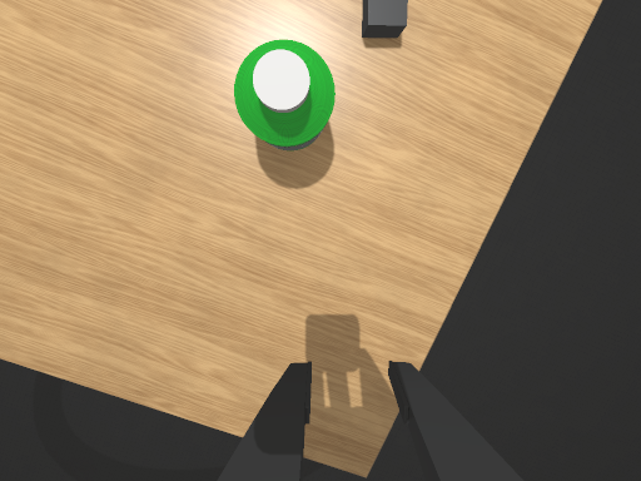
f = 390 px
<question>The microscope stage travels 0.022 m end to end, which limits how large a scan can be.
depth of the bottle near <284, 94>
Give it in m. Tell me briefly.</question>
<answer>Roughly 0.205 m.</answer>
